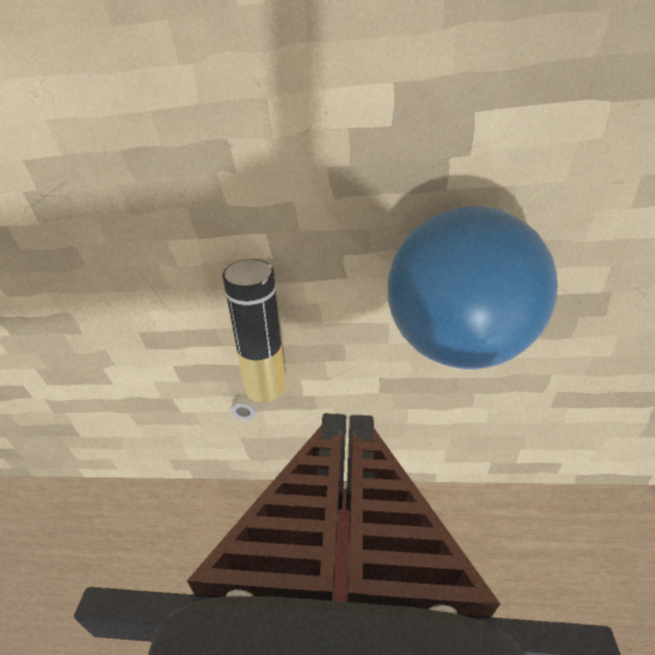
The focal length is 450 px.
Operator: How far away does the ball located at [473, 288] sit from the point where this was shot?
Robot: Along the camera's viewing axis, the ball located at [473, 288] is 5 inches out.
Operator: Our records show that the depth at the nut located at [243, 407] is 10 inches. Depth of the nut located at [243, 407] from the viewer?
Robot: The nut located at [243, 407] sits 10 inches from the camera.
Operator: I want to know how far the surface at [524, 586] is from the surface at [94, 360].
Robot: Straight-line distance, the surface at [524, 586] to the surface at [94, 360]: 92 inches.
